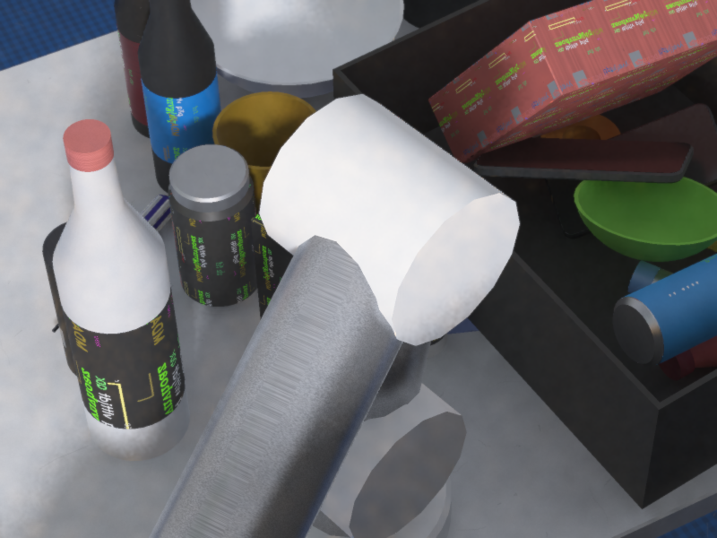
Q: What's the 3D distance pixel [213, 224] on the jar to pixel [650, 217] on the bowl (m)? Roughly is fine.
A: approx. 0.3 m
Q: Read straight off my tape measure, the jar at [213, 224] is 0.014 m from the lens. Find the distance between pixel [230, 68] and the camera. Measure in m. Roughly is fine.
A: approx. 1.6 m
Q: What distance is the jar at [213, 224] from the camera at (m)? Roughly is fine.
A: Roughly 1.4 m. The 0.014 m figure must have the wrong number or unit.
